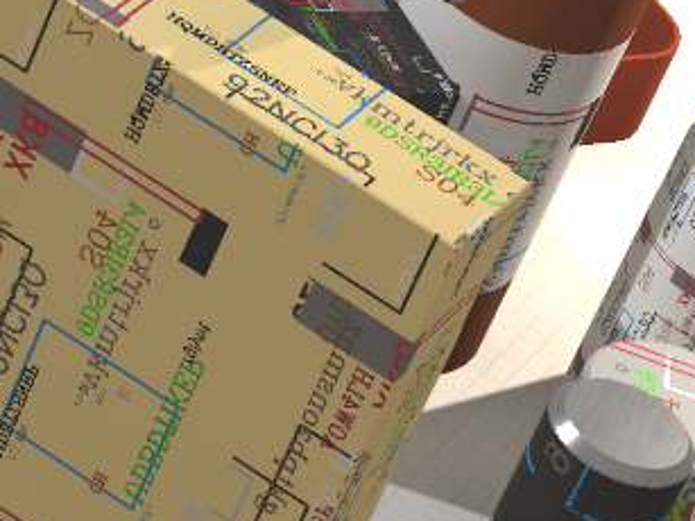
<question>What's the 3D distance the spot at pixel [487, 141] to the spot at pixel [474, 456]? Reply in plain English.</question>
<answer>Taking depth into account, the spot at pixel [487, 141] and the spot at pixel [474, 456] are 12 cm apart.</answer>
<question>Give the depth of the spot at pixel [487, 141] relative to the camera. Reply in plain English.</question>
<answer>The spot at pixel [487, 141] sits 207 cm from the camera.</answer>
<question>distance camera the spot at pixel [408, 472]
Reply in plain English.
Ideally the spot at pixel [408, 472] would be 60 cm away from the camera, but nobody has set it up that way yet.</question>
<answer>The distance between the lens and the spot at pixel [408, 472] is 209 cm.</answer>
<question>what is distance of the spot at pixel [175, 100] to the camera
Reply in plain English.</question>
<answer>In camera coordinates, the spot at pixel [175, 100] has a depth of 171 cm.</answer>
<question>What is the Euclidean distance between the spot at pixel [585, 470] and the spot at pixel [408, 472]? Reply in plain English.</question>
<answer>The direct distance between the spot at pixel [585, 470] and the spot at pixel [408, 472] works out to 19 cm.</answer>
